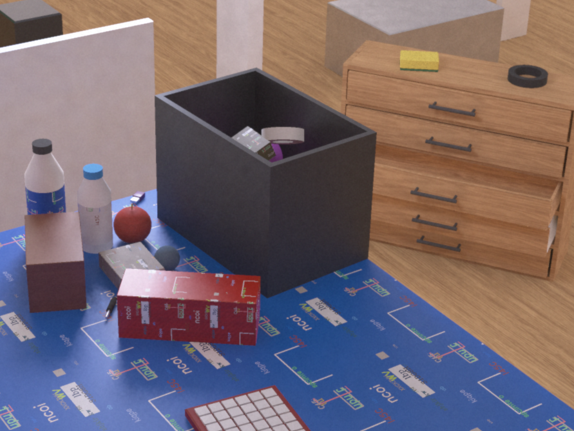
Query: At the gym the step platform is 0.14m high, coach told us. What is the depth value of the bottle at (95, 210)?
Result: 2.02m
